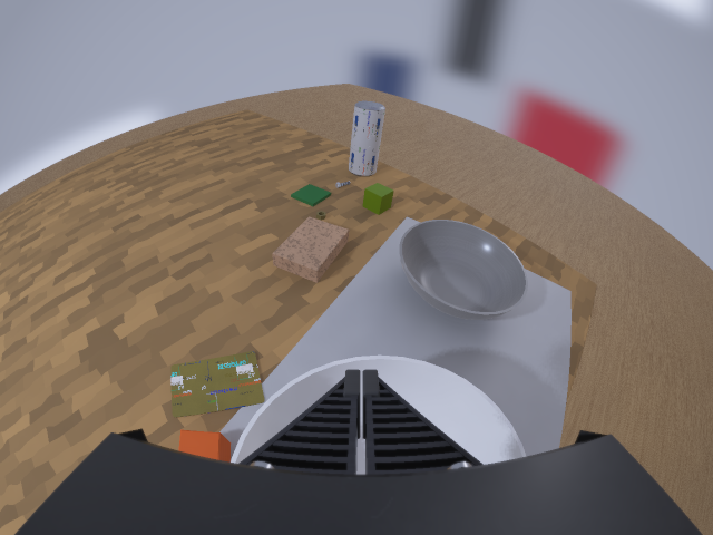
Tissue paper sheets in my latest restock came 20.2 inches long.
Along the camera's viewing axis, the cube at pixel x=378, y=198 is 17.6 inches out.
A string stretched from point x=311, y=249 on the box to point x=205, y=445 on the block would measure 9.5 inches.
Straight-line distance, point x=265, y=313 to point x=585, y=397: 58.9 inches.
